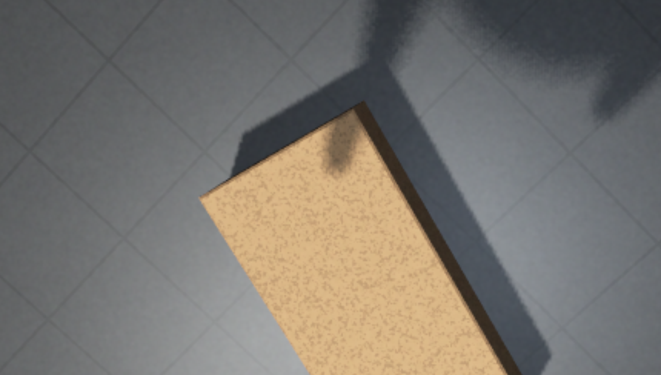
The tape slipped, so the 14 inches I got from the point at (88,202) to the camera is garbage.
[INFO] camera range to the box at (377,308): 8.4 inches
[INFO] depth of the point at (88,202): 10 inches
